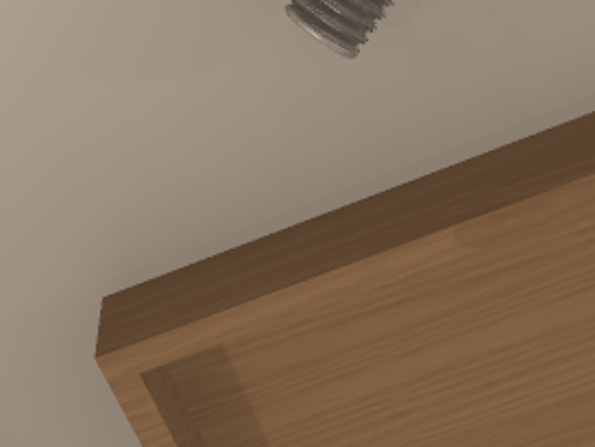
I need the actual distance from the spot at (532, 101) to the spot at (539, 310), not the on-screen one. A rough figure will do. 2 inches
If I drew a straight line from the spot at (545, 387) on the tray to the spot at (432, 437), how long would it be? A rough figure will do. 1 inch
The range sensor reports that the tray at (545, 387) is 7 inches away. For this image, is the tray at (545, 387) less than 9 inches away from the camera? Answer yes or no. yes
